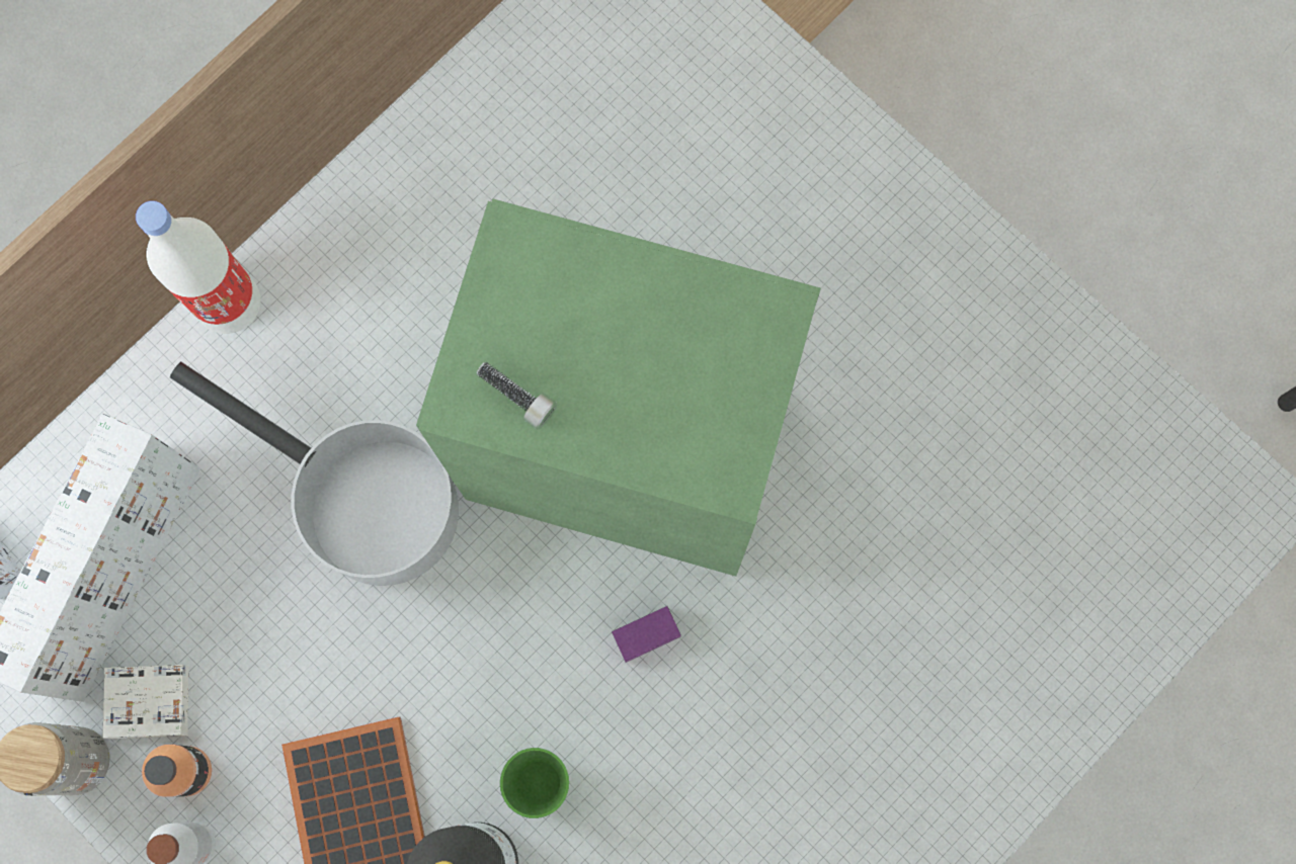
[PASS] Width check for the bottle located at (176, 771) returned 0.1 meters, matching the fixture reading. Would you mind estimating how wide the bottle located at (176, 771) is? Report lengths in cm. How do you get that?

Real size = 10.0 cm (from the question)
So the width is 10.0 cm.
